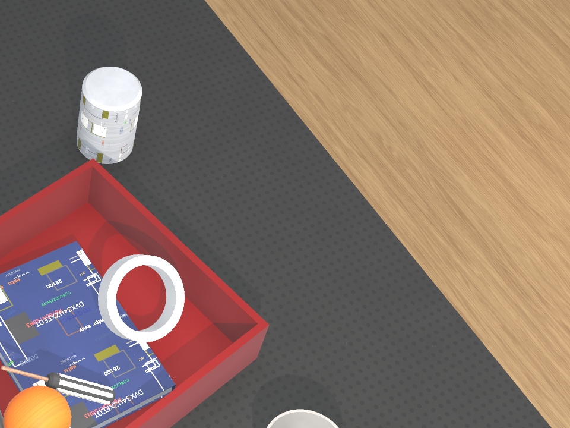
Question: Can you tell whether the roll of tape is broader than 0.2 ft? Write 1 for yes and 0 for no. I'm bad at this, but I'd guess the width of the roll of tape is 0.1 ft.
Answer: 1

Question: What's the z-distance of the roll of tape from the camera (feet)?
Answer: 4.6

